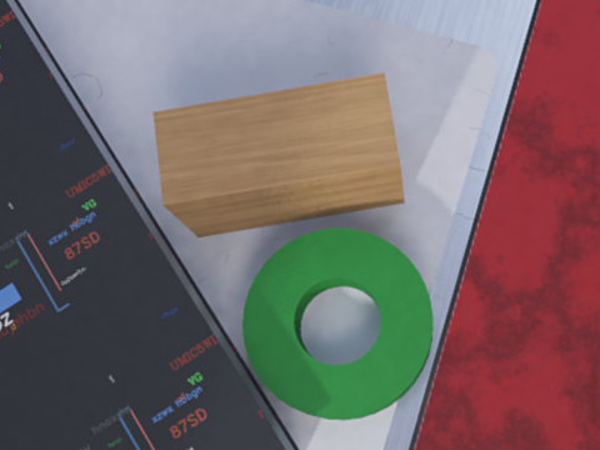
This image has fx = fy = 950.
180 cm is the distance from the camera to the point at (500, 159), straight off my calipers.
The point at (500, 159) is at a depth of 180 cm.
